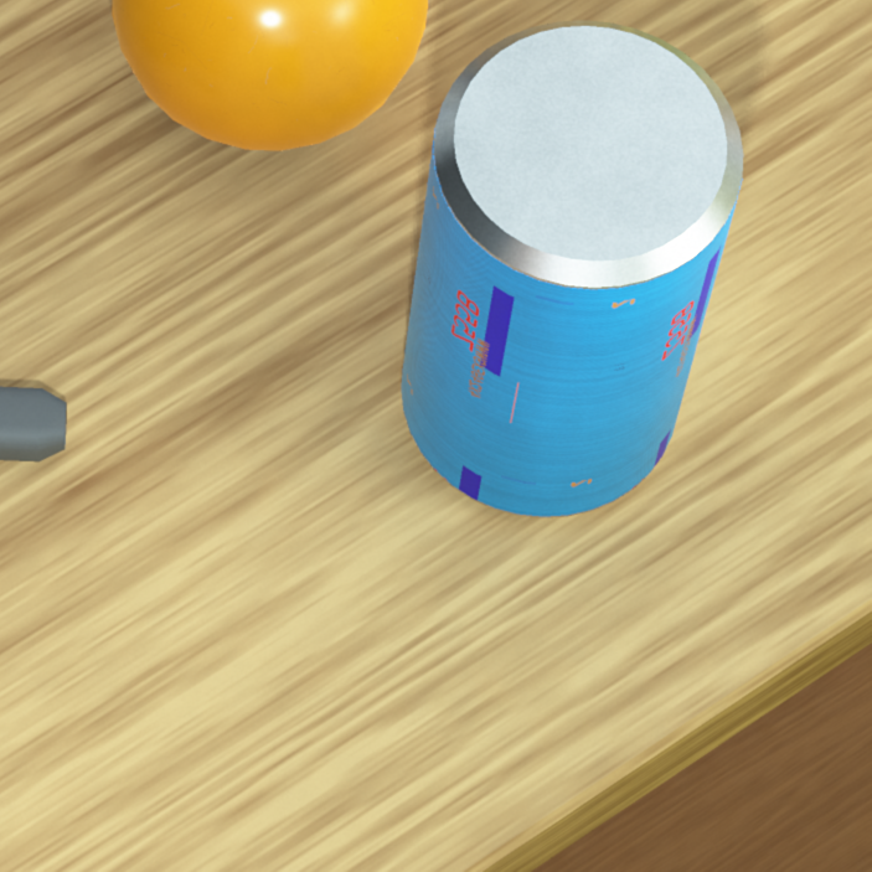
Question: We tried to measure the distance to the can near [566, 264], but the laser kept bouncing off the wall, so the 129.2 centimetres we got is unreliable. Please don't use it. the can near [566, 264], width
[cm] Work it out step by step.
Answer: Depth ≈ 86.7 cm
Edge pixels: (421, 233), (708, 304)
Apparent size = sqrt((708 - 421)^2 + (304 - 233)^2) = 296 px
Focal length ≈ 3970 px
Real size = depth * apparent size / focal length = 86.7 * 296 / 3970 = 6.5 cm
